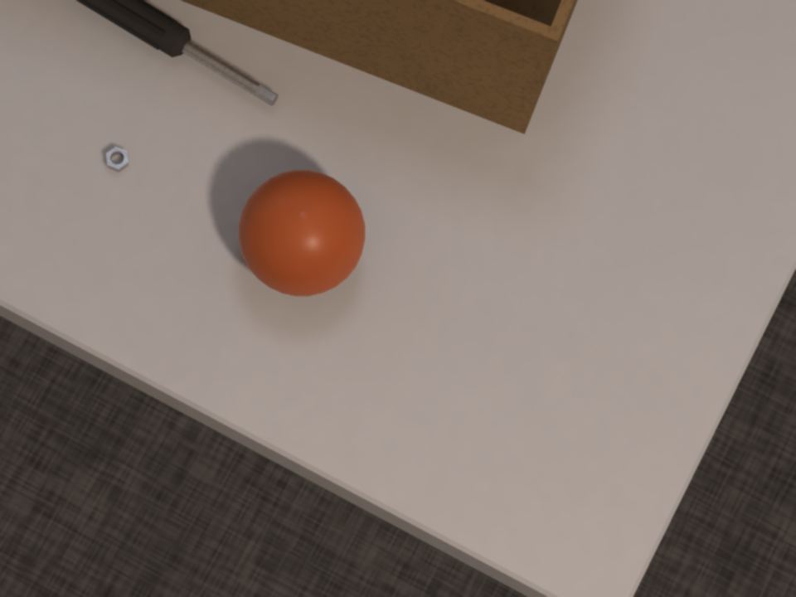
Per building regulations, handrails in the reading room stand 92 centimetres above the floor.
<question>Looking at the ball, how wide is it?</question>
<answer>Approx. 5.5 centimetres</answer>
